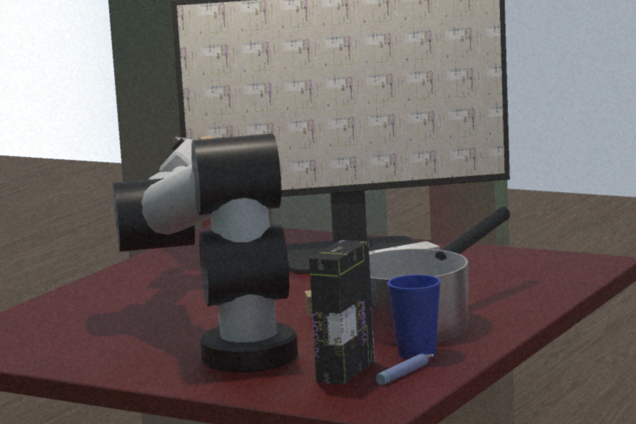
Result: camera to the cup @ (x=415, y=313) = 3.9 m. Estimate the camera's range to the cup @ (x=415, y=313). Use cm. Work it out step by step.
Depth = 390.0 cm (from the question)
There's nothing to calculate: the depth is 390.0 cm.
